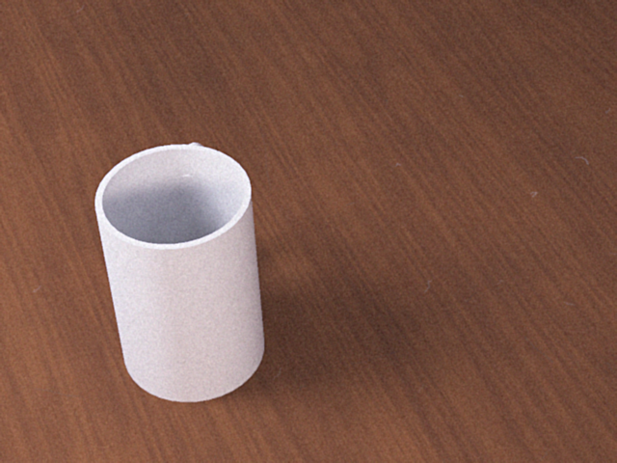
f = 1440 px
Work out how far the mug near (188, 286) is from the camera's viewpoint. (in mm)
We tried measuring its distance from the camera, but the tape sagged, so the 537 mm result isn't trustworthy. 692 mm
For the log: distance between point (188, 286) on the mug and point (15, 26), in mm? 381 mm
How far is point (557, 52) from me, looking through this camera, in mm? 955 mm
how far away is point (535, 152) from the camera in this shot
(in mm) 883 mm
